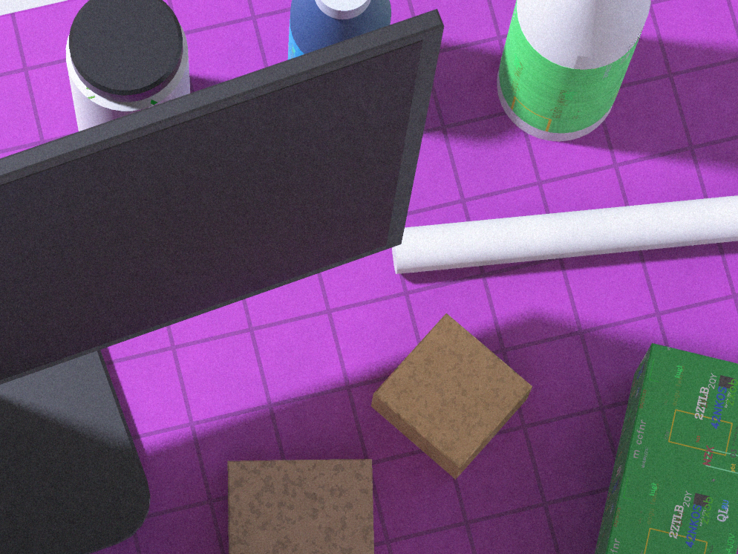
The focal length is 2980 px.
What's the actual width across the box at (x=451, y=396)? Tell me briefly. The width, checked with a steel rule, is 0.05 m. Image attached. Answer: According to the information above, 0.05 m.
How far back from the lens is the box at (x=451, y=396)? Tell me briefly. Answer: It's 1.27 m away.
